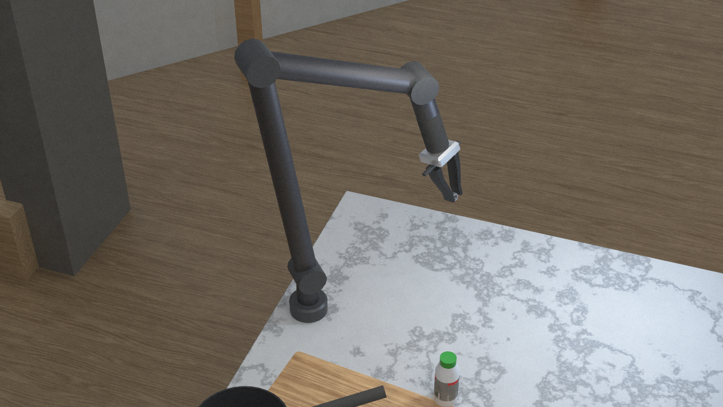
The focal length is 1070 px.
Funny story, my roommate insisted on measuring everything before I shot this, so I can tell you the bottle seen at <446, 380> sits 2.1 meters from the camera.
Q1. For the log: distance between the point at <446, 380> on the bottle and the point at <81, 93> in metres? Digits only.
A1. 1.84

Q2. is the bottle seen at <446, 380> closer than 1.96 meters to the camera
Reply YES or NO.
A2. NO

